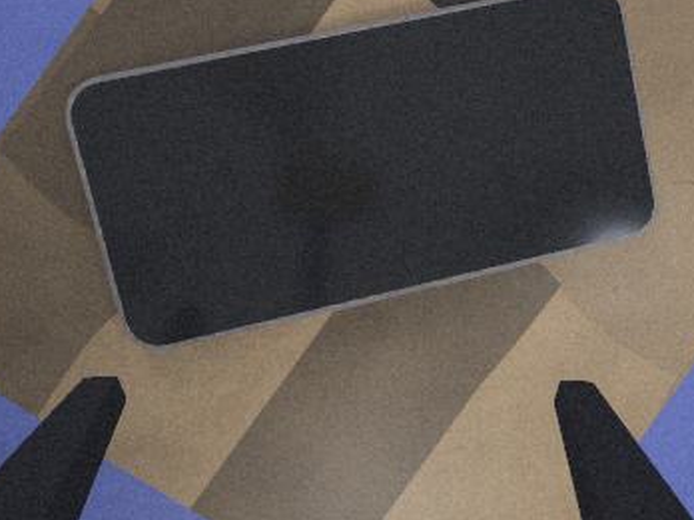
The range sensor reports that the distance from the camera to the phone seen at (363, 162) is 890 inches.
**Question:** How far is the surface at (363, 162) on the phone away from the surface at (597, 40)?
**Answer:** 2.9 inches

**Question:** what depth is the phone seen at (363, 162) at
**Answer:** 890 inches can't be right. It looks like about 6.1 inches.

